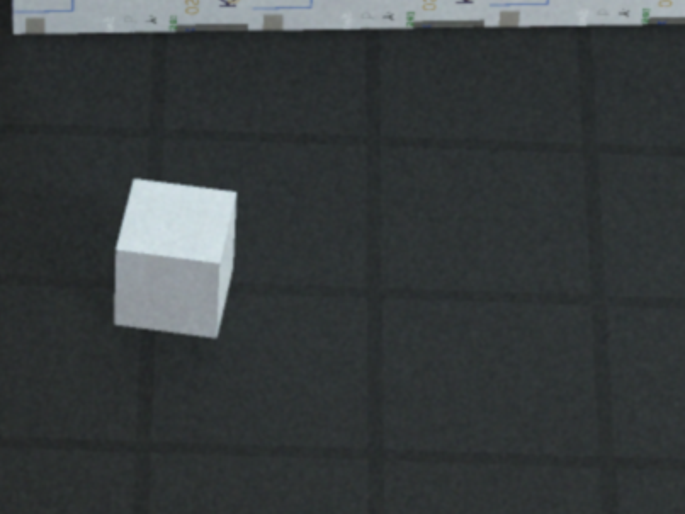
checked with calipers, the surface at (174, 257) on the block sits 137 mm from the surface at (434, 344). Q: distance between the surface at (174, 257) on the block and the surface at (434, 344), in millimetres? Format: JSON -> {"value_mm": 137}
